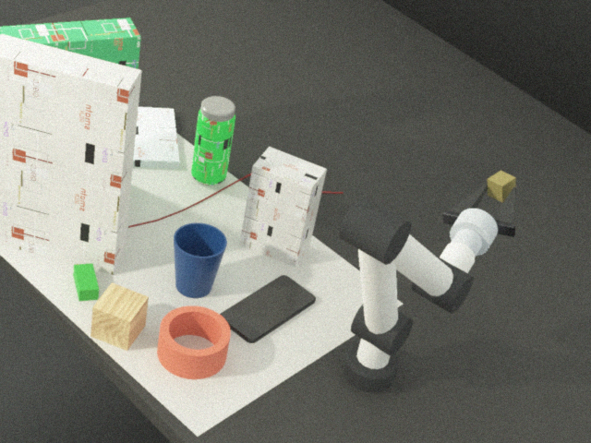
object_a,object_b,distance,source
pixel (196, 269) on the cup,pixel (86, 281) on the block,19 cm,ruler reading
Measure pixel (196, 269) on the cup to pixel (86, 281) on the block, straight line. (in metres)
The stated value is 0.19 meters.

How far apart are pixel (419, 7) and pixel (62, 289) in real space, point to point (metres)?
Straight line: 1.32 meters.

